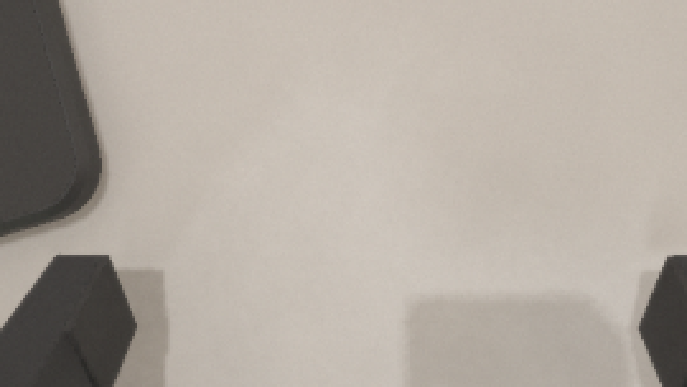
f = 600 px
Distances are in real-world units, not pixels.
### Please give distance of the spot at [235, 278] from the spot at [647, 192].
82 mm

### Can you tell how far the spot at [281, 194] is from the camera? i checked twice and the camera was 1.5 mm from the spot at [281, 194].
About 118 mm, going by the photo. Is 1.5 mm a typo?

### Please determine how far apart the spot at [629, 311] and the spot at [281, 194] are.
71 mm

